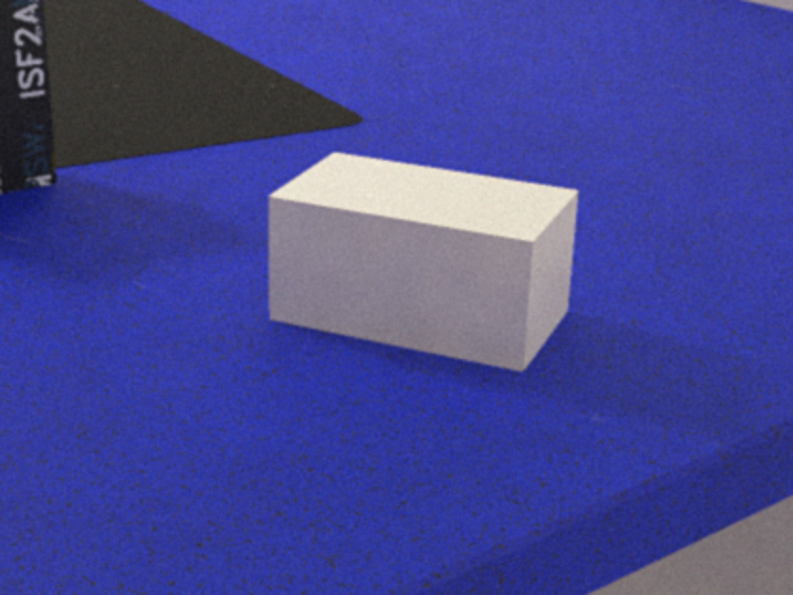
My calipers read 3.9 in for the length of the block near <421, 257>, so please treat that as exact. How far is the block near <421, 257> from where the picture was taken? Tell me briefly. The depth is 16.7 in.
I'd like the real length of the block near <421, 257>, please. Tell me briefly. 3.9 in end to end.
